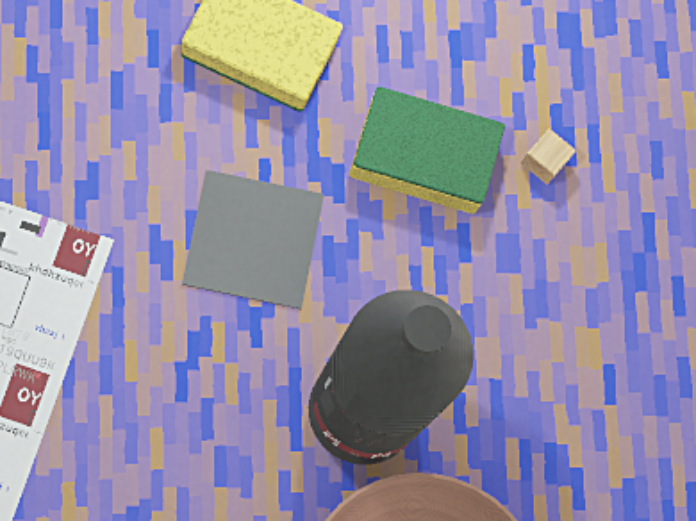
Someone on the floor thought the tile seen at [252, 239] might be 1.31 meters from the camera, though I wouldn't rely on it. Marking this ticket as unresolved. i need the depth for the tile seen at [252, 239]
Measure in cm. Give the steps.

Physical span ≈ 9.6 cm
Edge pixels: (195, 227), (310, 251)
Apparent span = sqrt((310 - 195)^2 + (251 - 227)^2) = 117 px
Focal length ≈ 1850 px
Distance from the camera = focal length * physical span / apparent span = 1850 * 9.6 / 117 = 151.8 cm
